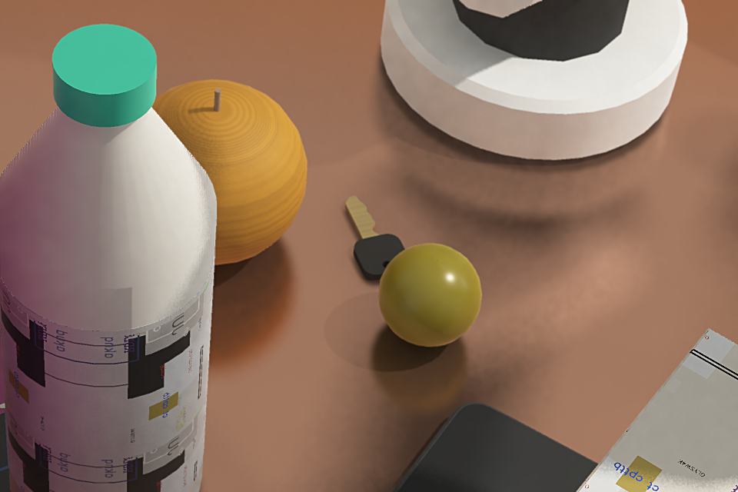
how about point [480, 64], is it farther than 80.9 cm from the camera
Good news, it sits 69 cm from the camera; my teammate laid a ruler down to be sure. No
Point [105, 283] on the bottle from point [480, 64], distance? 23.2 cm
